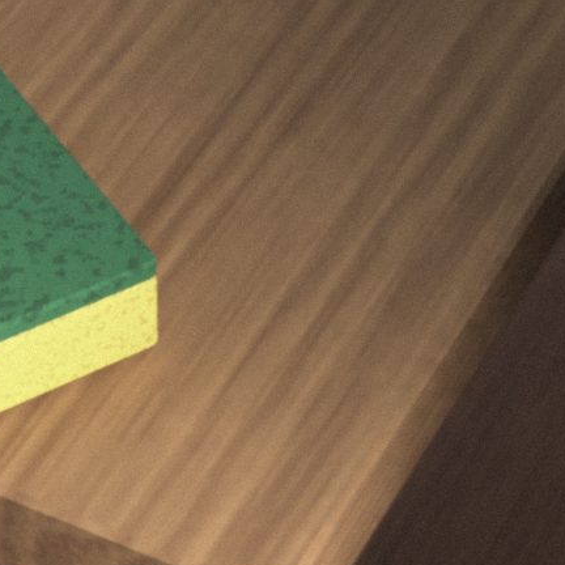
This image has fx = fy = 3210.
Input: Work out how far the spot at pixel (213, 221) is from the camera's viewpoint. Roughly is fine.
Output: 82cm
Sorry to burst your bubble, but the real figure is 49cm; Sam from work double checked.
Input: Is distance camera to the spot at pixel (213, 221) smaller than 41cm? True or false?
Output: False
